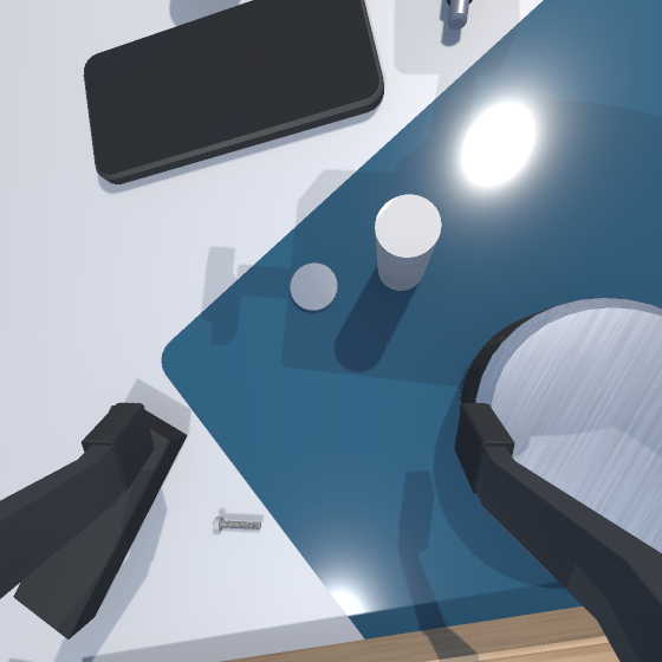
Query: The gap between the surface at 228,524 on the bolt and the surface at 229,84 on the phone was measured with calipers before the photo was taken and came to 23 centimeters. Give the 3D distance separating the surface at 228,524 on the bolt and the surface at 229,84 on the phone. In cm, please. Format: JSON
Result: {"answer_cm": 23}
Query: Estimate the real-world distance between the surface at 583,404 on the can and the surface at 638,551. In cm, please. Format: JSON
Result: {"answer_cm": 6.2}
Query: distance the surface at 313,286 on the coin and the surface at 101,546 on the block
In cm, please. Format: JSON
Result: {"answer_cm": 16.2}
